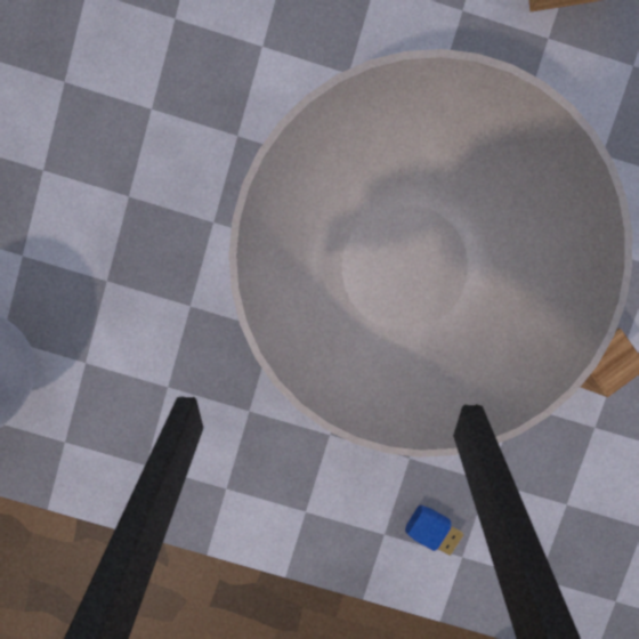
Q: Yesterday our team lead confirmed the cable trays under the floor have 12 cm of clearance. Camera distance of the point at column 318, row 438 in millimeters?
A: about 209 mm
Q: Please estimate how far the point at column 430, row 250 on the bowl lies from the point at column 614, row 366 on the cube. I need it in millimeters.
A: about 103 mm
